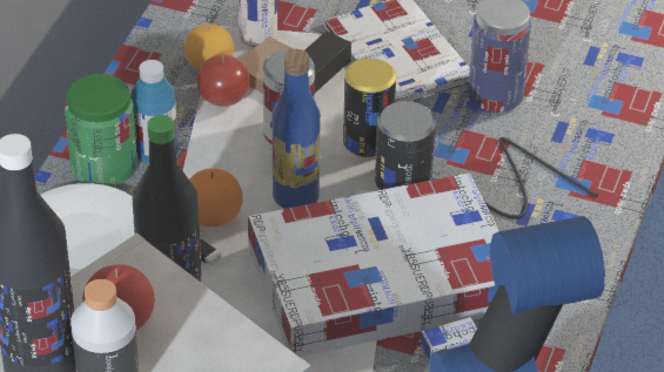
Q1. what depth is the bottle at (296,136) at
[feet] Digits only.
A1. 8.5

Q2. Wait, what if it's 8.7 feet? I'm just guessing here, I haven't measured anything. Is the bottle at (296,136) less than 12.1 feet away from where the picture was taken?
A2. yes

